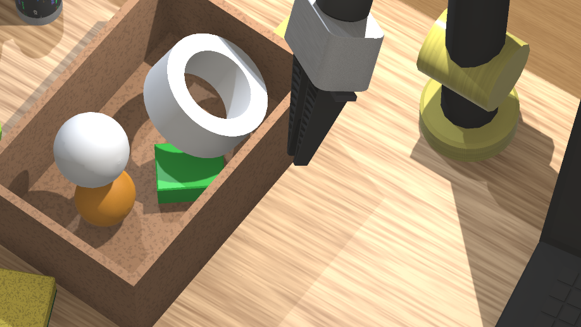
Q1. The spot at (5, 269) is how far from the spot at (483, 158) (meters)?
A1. 0.49 m

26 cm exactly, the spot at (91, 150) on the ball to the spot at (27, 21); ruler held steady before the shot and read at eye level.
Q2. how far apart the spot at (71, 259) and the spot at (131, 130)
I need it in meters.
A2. 0.2 m

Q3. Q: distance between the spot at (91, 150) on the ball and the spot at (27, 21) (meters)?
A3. 0.26 m

